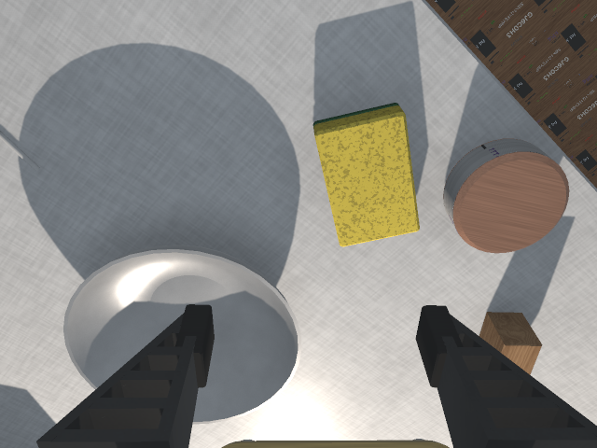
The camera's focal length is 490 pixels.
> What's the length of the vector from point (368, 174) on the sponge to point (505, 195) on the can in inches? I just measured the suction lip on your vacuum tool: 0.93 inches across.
The distance from point (368, 174) on the sponge to point (505, 195) on the can is 3.9 inches.
